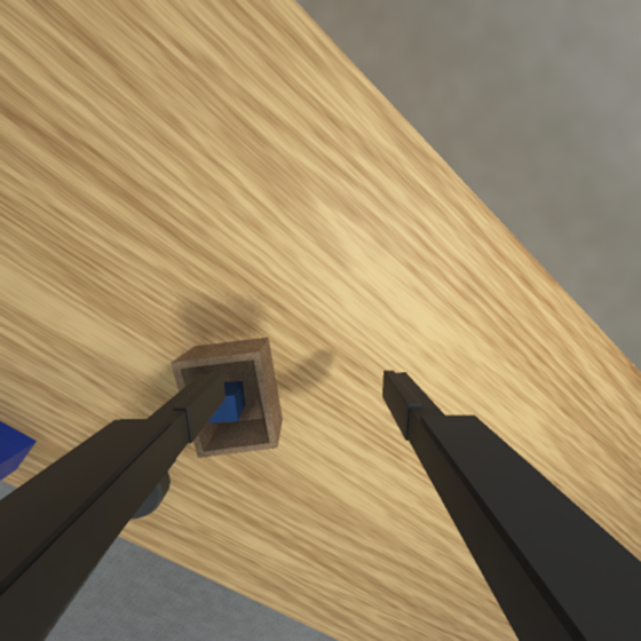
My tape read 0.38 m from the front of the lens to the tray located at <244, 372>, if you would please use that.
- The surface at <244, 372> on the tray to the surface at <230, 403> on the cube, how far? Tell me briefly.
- It comes to 0.053 m.
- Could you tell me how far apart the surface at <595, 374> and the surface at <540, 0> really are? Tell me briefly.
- It comes to 0.581 m.
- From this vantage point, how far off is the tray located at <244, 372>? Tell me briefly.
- 0.38 m, as you mentioned.
